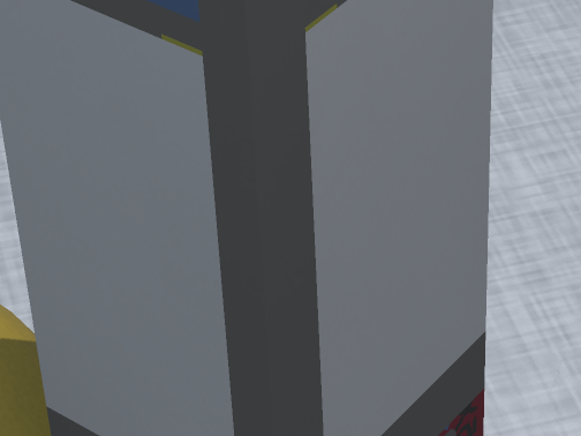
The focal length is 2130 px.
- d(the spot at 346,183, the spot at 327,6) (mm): 25
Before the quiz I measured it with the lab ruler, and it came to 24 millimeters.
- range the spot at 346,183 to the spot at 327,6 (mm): 24
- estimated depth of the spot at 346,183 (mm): 228
